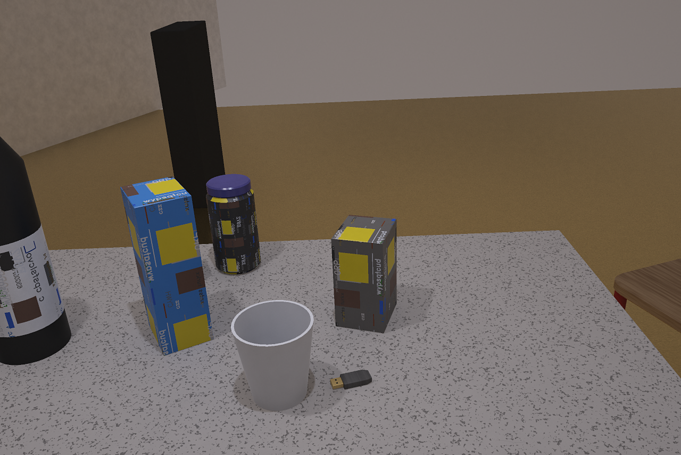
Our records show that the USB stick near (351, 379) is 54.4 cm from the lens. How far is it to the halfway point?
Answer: 27.2 cm.
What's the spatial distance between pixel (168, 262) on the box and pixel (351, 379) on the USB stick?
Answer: 20.7 cm.
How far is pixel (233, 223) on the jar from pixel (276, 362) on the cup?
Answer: 26.8 cm.
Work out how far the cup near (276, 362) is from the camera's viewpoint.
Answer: 48.8 cm.
